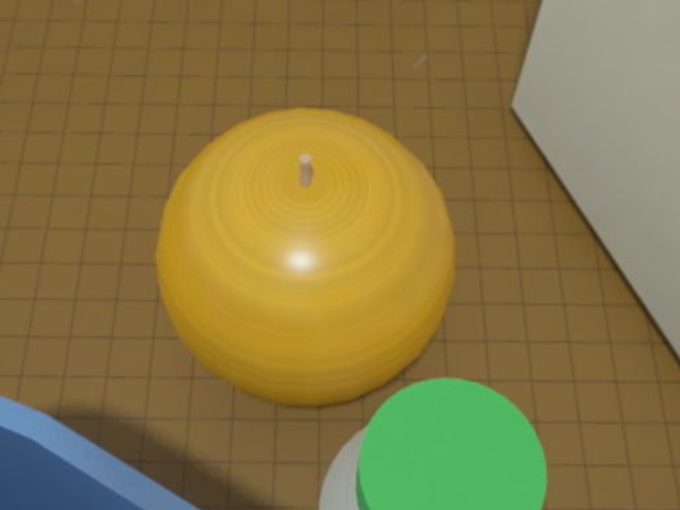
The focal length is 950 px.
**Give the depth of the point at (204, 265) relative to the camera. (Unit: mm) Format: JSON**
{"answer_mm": 222}

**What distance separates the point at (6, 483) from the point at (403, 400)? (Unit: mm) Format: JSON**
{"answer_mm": 115}

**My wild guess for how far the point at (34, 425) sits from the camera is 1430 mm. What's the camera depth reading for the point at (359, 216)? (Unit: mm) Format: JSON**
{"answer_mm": 219}

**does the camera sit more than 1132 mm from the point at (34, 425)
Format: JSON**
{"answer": false}

